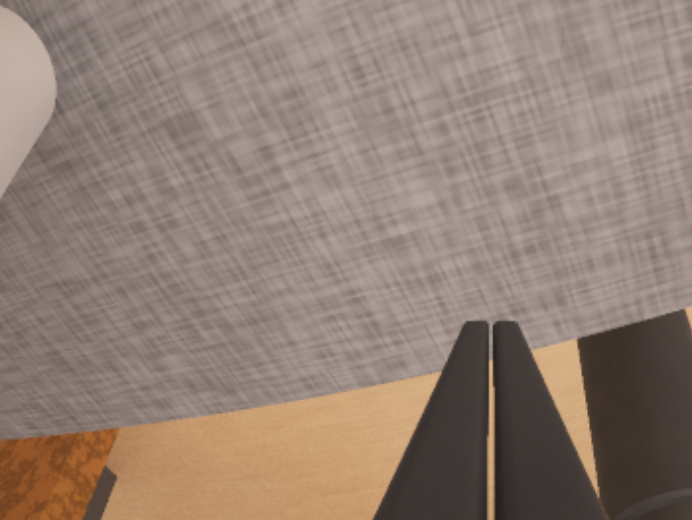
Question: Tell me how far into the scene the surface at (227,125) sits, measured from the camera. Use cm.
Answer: Roughly 26.1 cm

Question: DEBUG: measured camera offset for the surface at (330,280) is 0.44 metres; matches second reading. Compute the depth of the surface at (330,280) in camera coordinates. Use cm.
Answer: 44 cm

